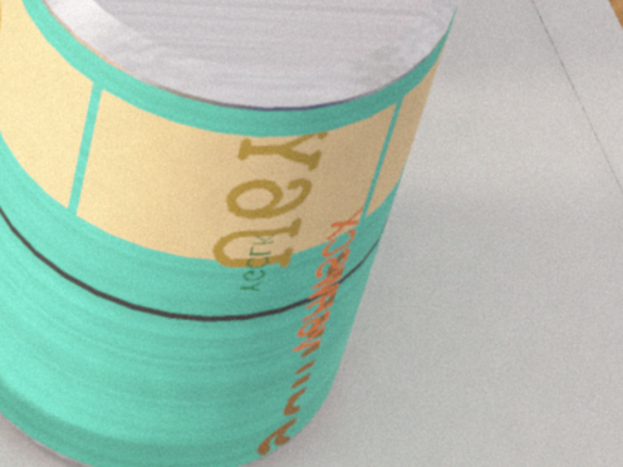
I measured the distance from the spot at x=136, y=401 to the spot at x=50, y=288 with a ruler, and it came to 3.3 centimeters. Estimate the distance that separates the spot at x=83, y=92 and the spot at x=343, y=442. ~13.7 centimeters
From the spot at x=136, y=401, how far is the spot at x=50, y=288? 3.3 centimeters
